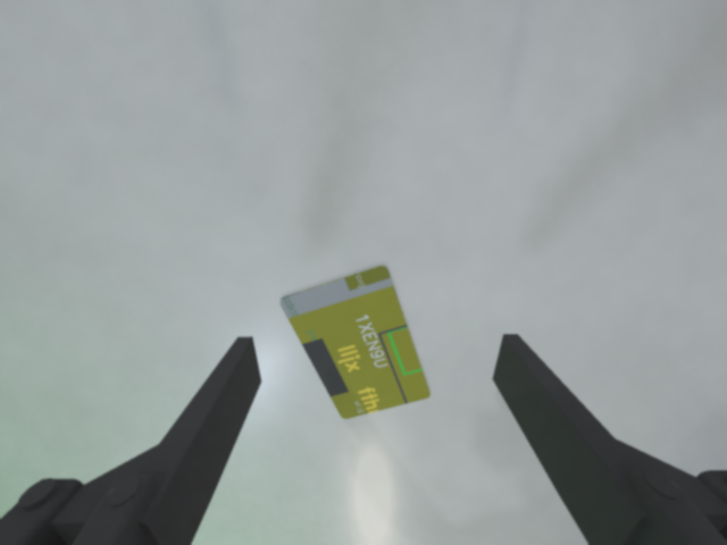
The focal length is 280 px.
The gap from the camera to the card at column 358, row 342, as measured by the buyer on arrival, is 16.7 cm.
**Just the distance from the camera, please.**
16.7 cm

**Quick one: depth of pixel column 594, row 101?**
approximately 11.9 cm

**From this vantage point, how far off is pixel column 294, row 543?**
approximately 25.9 cm

